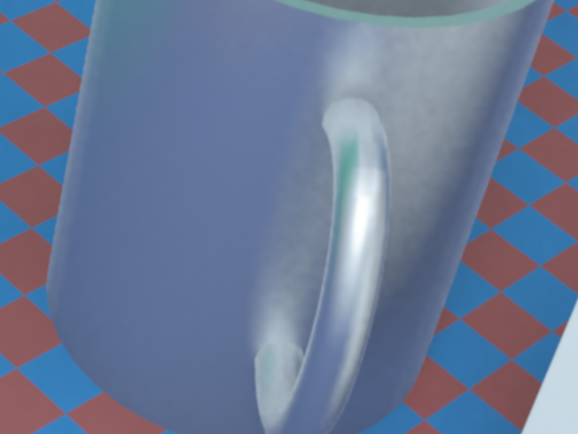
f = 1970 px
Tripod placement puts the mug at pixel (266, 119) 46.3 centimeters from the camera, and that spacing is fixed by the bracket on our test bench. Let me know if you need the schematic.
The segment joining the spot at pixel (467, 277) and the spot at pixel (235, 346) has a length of 12.1 centimeters.
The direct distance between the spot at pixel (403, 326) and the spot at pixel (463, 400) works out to 5.2 centimeters.
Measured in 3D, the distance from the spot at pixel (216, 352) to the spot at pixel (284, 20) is 10.7 centimeters.
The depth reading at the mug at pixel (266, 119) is 46.3 centimeters.
